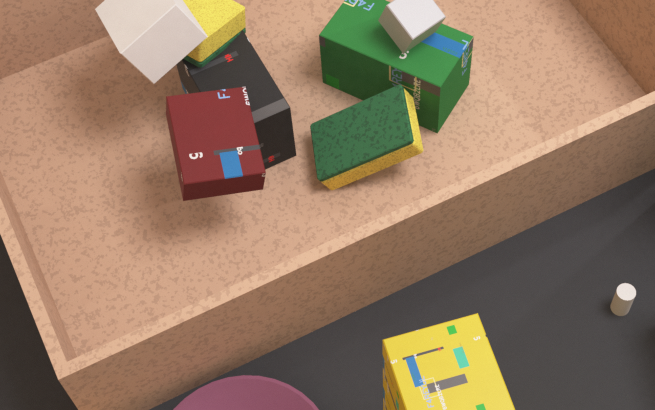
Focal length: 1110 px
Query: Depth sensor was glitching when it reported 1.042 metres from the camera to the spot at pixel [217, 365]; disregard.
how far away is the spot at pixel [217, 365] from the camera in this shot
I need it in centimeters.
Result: approximately 92 cm
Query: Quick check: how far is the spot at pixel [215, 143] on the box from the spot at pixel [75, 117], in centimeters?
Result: approximately 22 cm
